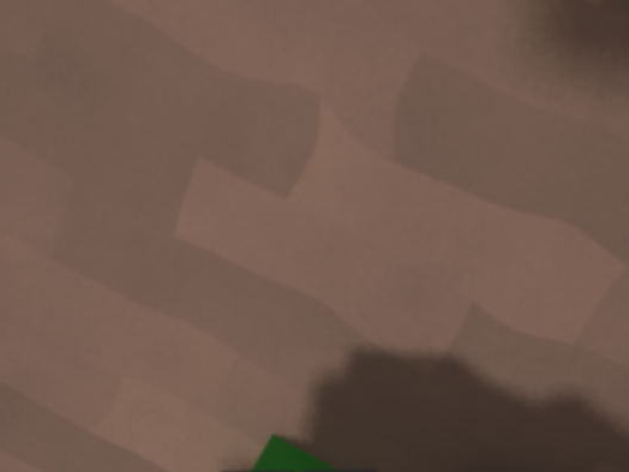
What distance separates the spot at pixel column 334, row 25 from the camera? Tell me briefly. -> Approximately 0.13 m.
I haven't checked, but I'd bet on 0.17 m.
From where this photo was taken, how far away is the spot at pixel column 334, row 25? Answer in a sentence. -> I'd estimate 0.13 m.
